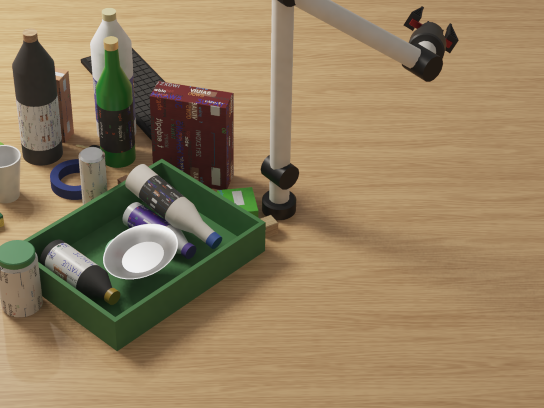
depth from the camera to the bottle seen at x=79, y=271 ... 2.69 m.
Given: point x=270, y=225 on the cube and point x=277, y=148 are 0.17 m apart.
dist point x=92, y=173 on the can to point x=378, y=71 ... 0.88 m.
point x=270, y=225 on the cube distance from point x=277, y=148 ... 0.17 m.
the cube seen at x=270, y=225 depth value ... 3.02 m.
